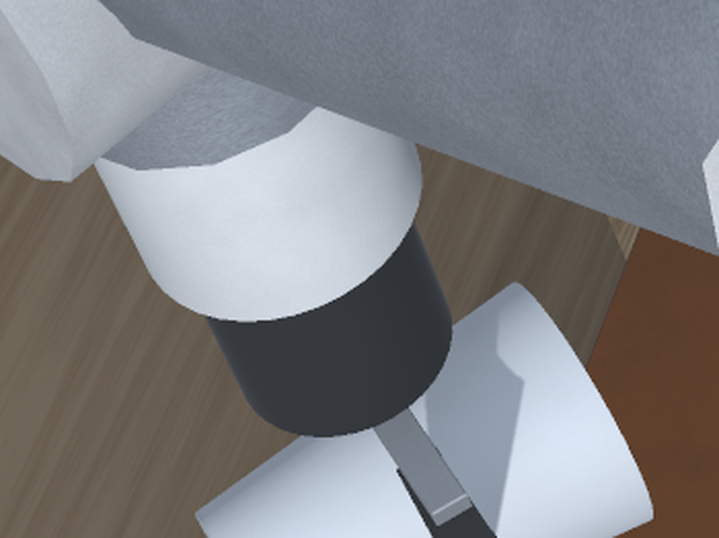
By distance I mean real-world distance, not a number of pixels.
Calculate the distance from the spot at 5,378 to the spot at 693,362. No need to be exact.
approx. 0.29 m

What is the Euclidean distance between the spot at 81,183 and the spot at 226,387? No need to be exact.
approx. 0.14 m

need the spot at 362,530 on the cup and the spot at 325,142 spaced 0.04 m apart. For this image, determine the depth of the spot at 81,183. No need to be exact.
approx. 1.4 m

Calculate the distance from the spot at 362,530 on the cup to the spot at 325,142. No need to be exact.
approx. 0.16 m

